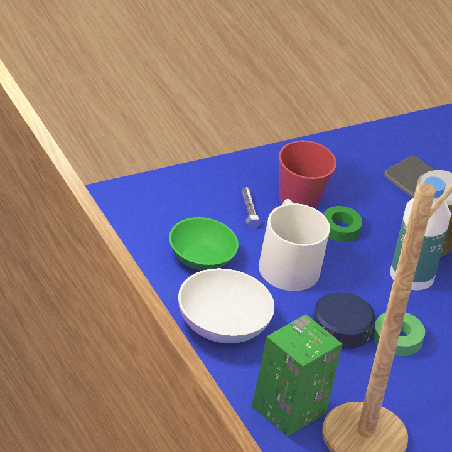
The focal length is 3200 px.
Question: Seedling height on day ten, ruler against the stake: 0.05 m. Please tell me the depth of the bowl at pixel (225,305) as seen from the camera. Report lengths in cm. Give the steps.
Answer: Real span: about 13.1 cm
Edge pixels: (179, 306), (274, 306)
Span in the image = 274 - 179 = 95 px
Distance = focal length * real span / span in the image = 3200 * 13.1 / 95 = 441.3 cm
